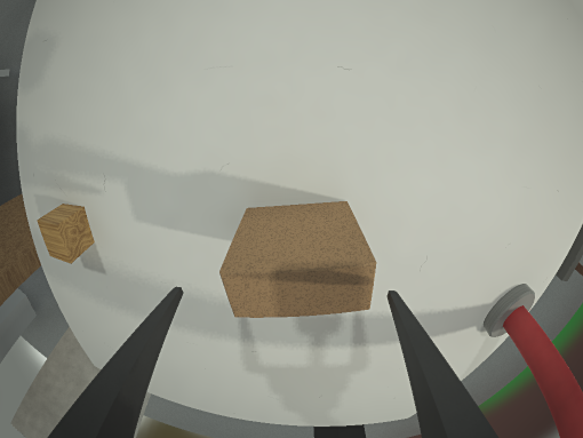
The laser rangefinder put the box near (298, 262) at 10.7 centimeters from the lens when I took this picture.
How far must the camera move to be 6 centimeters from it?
4.7 centimeters
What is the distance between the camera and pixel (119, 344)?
27.8 centimeters
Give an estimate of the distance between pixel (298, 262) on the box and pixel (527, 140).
22.7 centimeters
